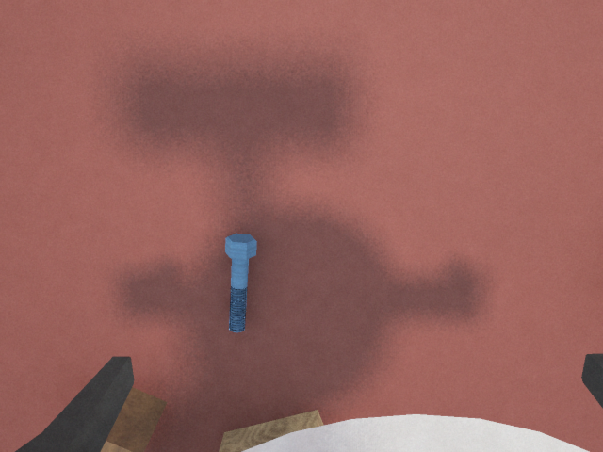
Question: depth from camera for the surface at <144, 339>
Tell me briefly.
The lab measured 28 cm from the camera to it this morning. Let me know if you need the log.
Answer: Depth: 28 cm.

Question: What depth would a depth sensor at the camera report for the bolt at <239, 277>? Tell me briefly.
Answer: The camera is 25.1 cm from the bolt at <239, 277>.

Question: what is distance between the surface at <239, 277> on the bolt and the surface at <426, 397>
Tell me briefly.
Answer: 12.7 cm

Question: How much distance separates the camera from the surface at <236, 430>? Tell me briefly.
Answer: The depth is 29.4 cm.

